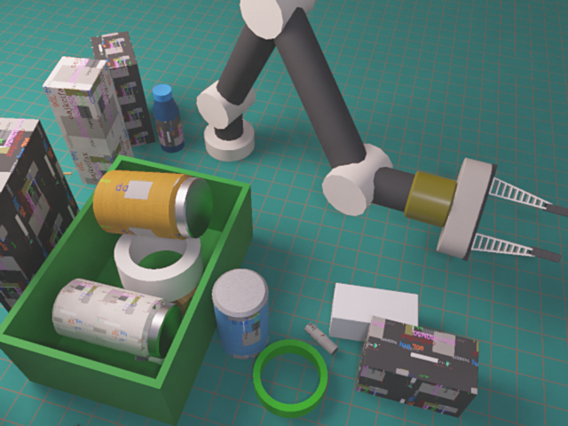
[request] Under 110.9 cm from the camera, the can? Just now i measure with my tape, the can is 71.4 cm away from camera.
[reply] Yep
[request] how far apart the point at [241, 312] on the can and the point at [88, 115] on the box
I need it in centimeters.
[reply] 46 cm
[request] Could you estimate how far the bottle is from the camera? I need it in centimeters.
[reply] 104.6 cm
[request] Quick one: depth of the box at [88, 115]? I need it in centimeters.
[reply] 91 cm
